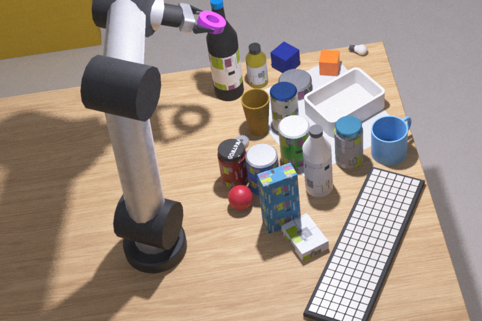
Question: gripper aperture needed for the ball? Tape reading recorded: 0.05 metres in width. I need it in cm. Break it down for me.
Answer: True span ≈ 5.0 cm (as stated)
So the width is 5.0 cm.
